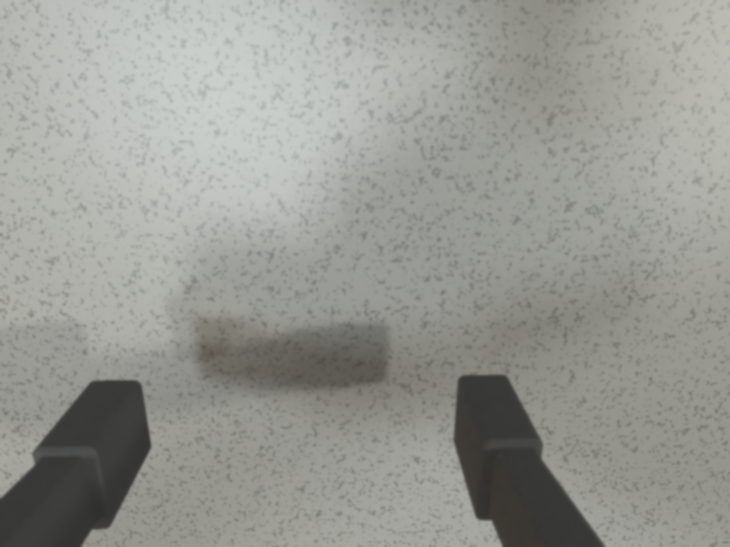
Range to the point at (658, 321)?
Somewhere near 5.7 in.
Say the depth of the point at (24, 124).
The depth is 5.1 in.
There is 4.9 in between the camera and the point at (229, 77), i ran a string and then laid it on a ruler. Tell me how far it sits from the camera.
4.9 in, going by the figure you gave.
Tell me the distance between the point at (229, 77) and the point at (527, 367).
4.2 in
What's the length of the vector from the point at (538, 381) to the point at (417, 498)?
I get 2.1 in.
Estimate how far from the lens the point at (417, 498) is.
The camera is 6.6 in from the point at (417, 498).
